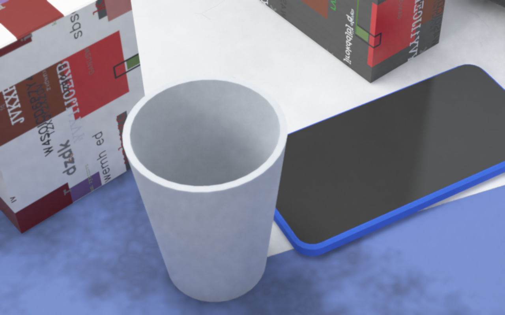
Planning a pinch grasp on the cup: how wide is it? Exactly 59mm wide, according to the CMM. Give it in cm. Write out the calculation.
Physical size: about 5.9 cm, as given
So the width is 5.9 cm.
